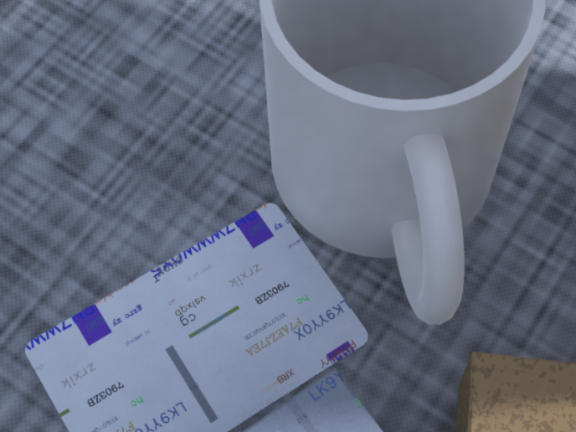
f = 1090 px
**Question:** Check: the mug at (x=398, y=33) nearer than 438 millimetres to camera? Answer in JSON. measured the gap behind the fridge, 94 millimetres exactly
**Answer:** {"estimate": true}

